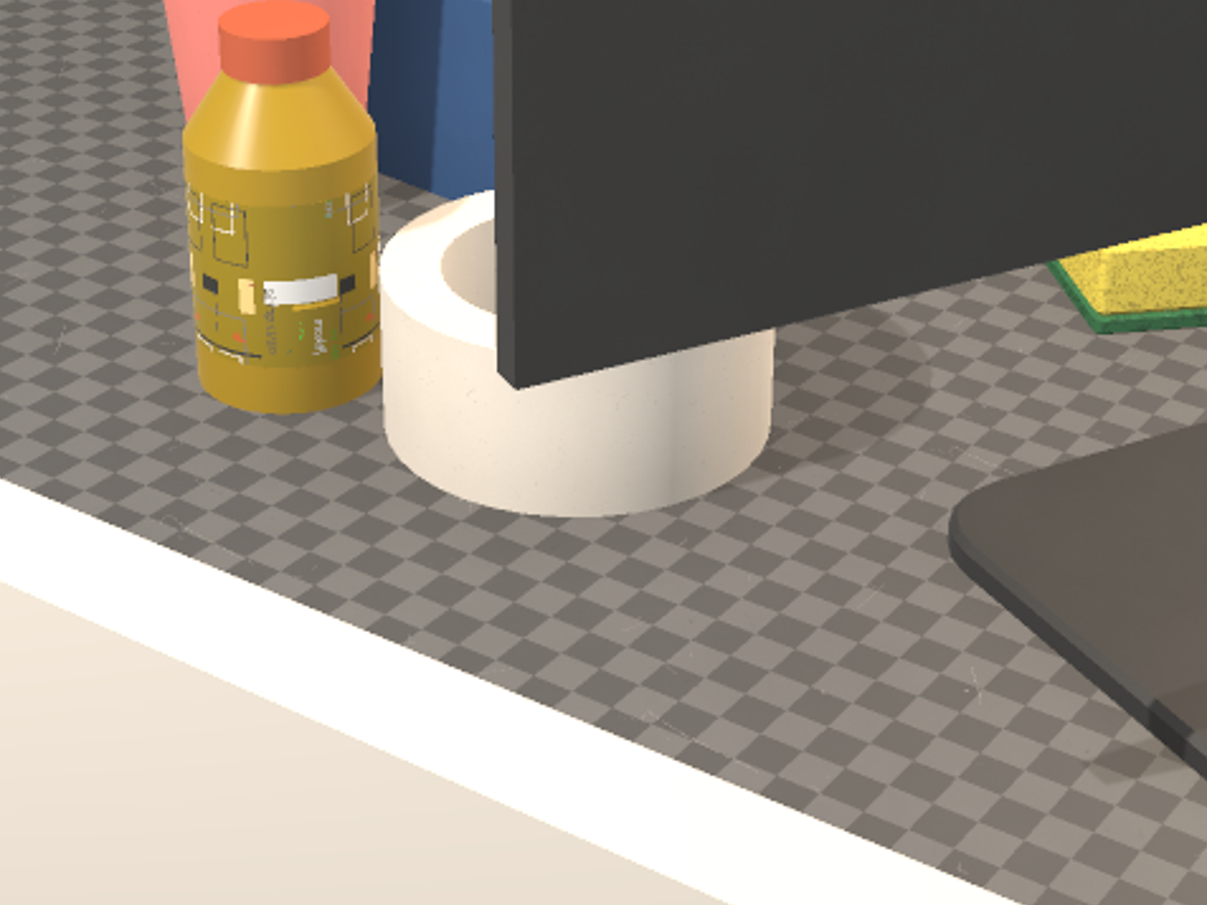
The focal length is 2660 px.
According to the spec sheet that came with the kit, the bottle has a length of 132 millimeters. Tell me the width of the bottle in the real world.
58 millimeters

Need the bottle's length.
132 millimeters

